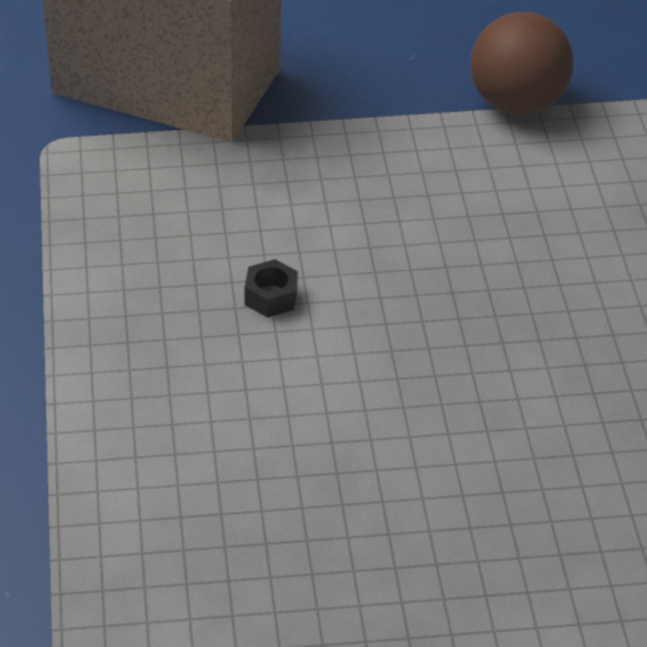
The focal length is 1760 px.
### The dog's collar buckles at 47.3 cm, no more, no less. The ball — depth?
72.2 cm

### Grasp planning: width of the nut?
2 cm

